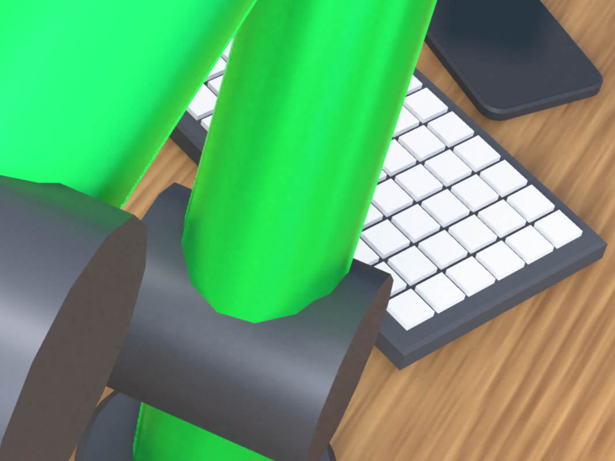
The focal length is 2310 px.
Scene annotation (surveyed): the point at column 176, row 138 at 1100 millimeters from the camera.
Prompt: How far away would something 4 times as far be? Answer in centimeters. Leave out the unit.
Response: 440

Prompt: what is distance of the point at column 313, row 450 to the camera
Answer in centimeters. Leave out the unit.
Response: 85.3

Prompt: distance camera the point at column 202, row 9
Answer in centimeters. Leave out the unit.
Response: 56.4

